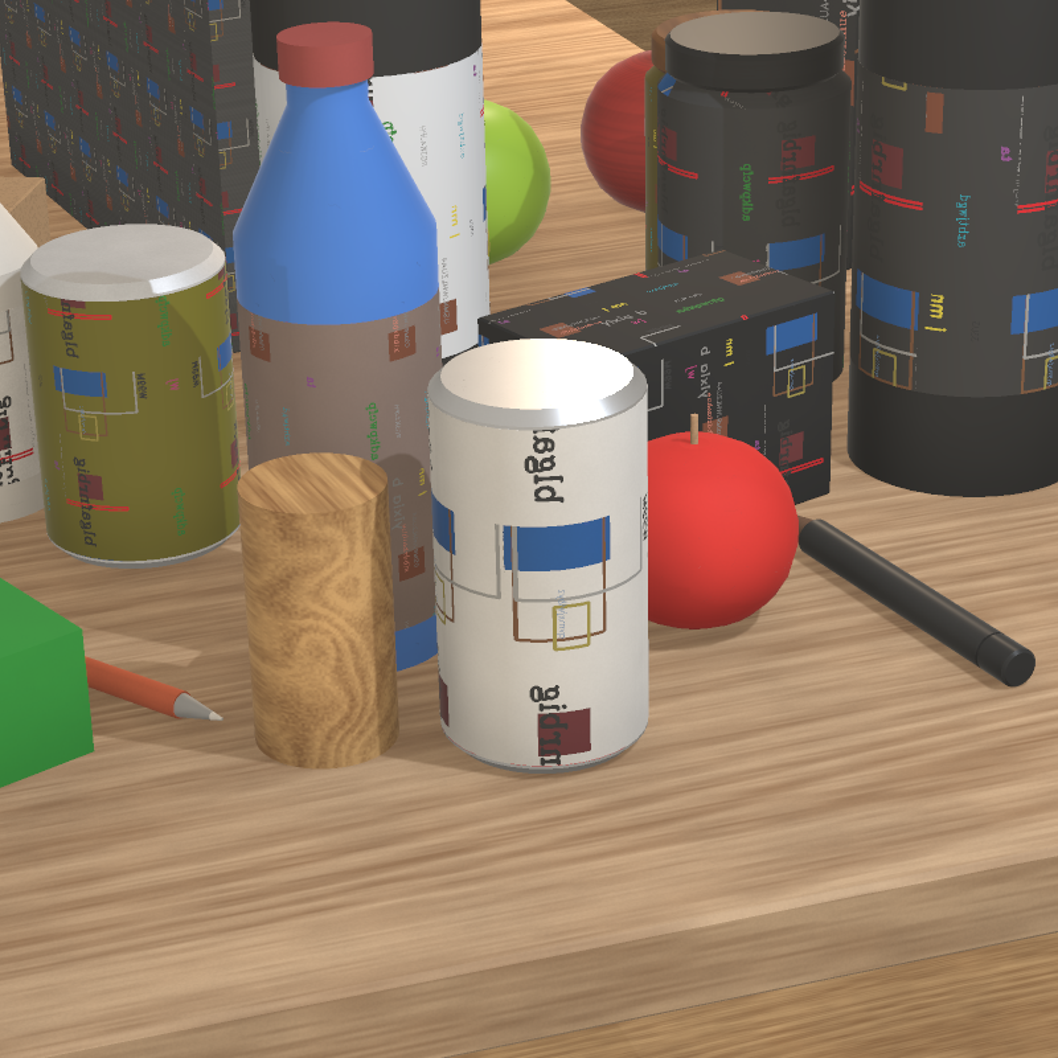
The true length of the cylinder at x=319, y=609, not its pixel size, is 9.8 cm.
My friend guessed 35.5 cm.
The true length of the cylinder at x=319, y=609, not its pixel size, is 9.8 cm.
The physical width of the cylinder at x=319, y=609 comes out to 4.5 cm.
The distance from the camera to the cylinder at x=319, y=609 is 84.3 cm.
